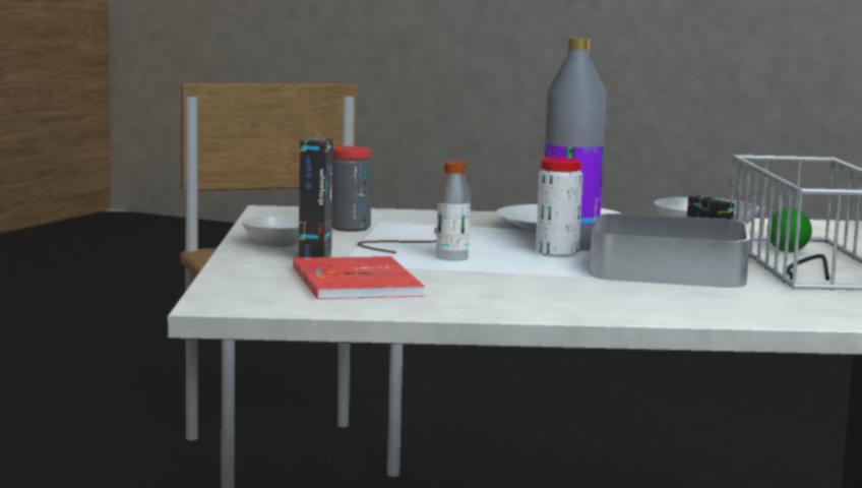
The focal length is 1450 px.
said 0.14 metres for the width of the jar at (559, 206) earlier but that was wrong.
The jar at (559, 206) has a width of 0.06 metres.
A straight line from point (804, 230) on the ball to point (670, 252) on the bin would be 0.34 metres long.
